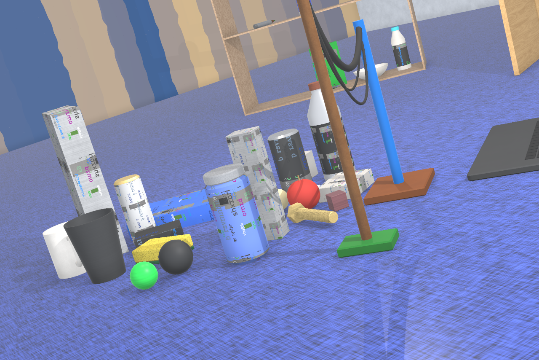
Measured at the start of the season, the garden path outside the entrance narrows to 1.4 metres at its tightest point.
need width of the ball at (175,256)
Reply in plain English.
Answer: About 0.055 metres.
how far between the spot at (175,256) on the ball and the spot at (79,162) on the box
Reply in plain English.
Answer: Around 0.331 metres.
